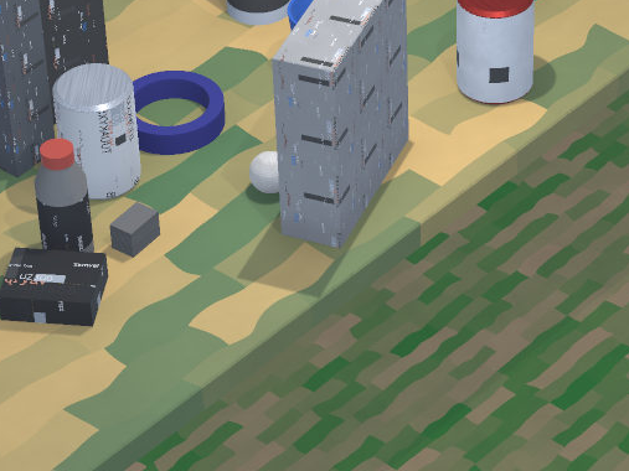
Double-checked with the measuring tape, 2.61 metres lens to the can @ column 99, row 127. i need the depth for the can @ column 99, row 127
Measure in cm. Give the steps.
Distance from the camera ≈ 261.0 cm (your figure)
So the depth is 261.0 cm.
